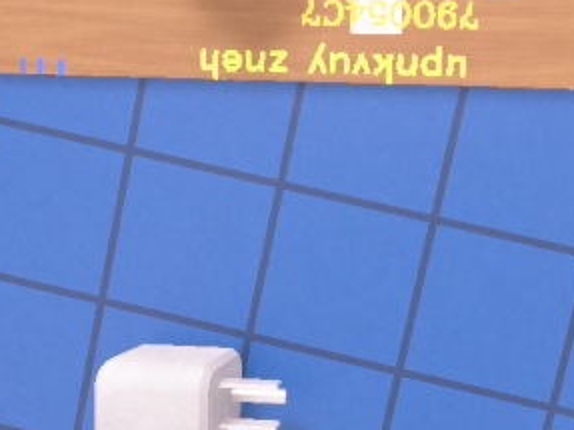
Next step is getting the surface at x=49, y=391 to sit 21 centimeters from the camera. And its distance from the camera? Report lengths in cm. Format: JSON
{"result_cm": 25.5}
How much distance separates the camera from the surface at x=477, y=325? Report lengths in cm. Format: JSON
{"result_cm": 22.3}
